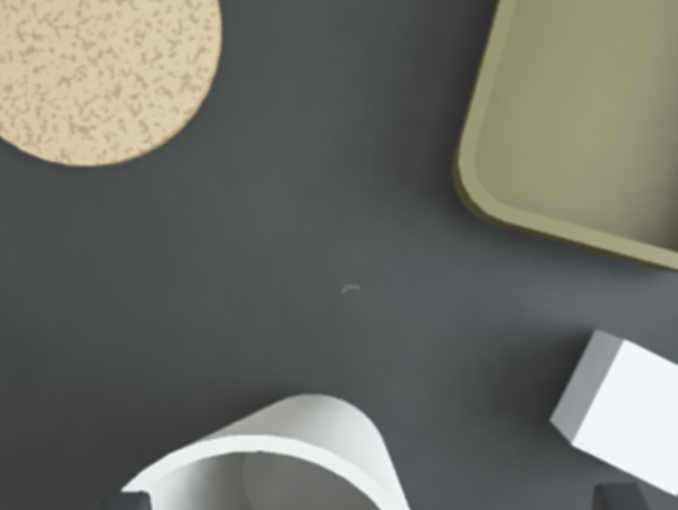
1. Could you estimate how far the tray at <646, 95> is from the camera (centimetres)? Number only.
25.5
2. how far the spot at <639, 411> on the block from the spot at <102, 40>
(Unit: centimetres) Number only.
20.2
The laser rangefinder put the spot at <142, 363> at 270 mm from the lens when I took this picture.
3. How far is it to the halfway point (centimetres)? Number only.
13.5
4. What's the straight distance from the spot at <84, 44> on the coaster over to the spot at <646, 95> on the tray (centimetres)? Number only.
18.1
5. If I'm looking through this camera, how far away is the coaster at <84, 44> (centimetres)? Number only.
26.7
